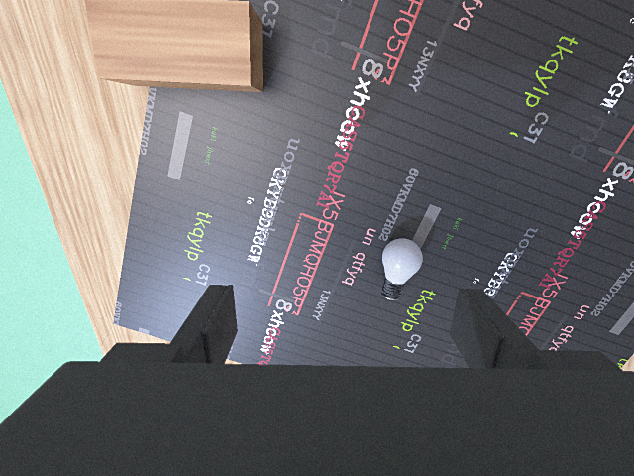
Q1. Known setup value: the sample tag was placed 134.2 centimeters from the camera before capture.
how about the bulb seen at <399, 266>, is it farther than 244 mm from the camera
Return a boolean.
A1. false

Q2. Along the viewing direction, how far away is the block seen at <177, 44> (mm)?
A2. 157 mm

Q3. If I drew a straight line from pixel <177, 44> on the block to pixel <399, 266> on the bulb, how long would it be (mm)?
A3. 177 mm

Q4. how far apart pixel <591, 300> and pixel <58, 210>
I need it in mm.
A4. 402 mm

